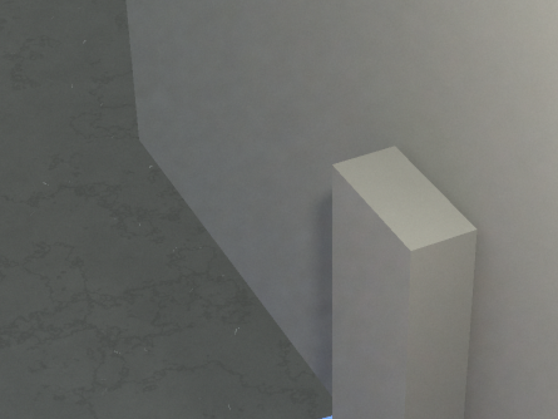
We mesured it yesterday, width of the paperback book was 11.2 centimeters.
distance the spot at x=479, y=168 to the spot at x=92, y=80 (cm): 195.1
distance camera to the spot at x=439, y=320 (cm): 51.3
